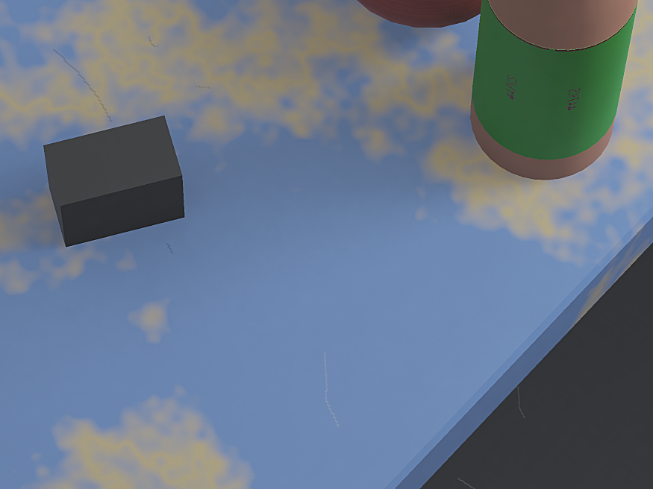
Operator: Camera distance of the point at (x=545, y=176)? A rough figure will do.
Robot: 1.13 m
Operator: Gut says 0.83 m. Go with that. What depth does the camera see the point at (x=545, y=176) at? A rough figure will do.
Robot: 1.13 m
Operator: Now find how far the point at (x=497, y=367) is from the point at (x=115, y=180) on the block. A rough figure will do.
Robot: 0.13 m
